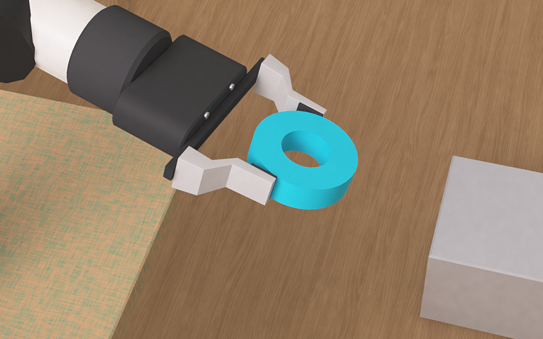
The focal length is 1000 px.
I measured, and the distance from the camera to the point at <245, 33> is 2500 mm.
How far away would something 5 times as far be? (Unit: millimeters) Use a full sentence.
Going by the figure you gave, it's 12500 mm.
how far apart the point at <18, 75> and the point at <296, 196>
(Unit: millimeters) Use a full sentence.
Between the point at <18, 75> and the point at <296, 196>, the distance is 206 mm.
